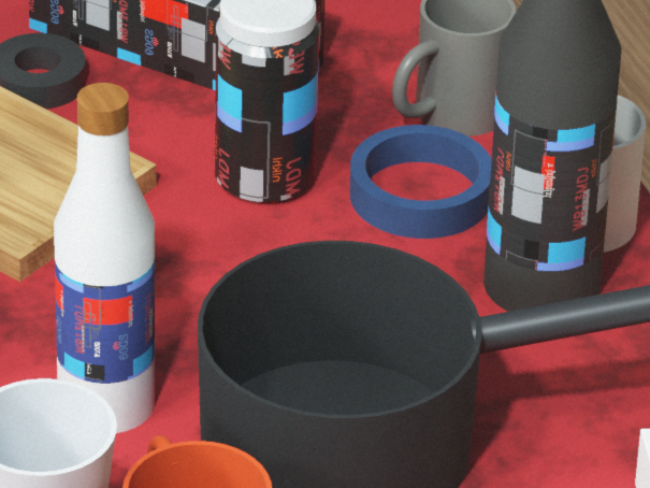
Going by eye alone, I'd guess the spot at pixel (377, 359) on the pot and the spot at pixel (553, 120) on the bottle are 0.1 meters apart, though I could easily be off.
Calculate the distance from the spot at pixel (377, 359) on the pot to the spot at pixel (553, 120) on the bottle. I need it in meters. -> 0.19 meters or so.
